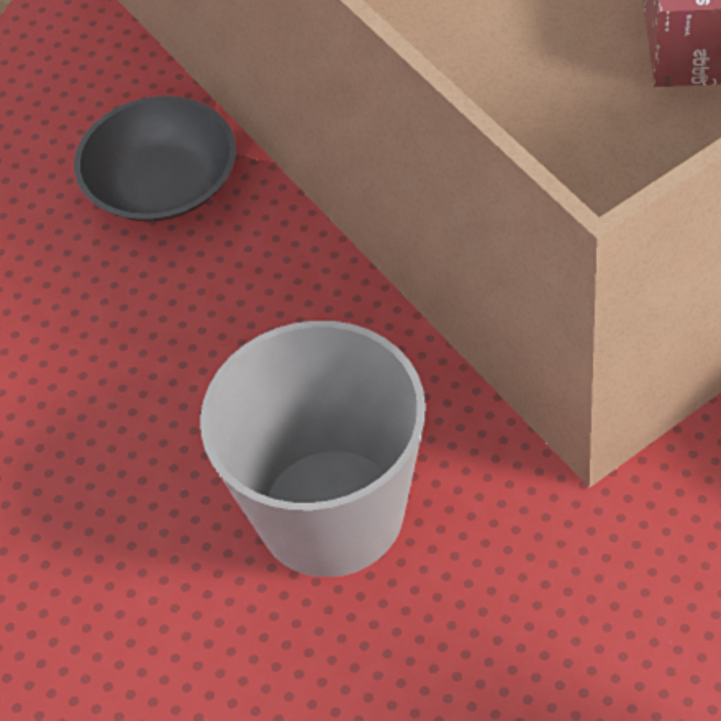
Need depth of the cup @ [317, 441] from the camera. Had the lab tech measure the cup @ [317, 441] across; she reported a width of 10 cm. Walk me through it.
Actual size: about 10.0 cm (your figure)
Edge pixels: (202, 422), (414, 467)
Apparent size = sqrt((414 - 202)^2 + (467 - 422)^2) = 217 px
Focal length: about 1860 px
Distance from the camera = focal length * actual size / apparent size = 1860 * 10.0 / 217 = 85.7 cm
